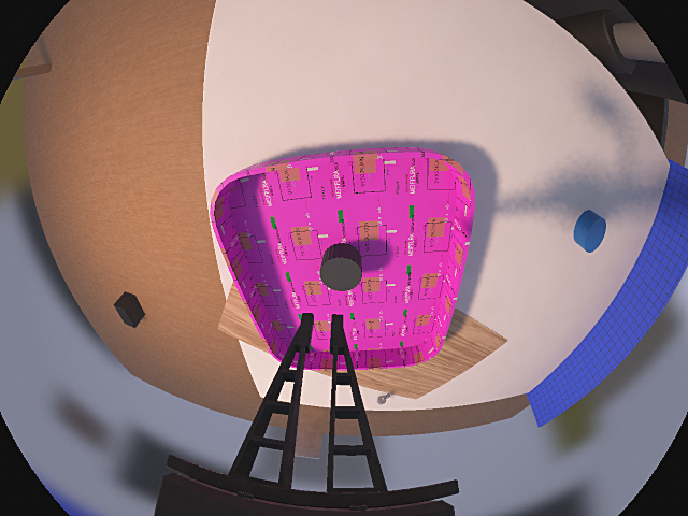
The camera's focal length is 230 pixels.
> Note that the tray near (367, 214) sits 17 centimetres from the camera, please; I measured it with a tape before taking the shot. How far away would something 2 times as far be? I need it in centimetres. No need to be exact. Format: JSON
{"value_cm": 34}
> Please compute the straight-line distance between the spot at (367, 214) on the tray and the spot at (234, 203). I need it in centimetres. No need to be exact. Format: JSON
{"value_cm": 10}
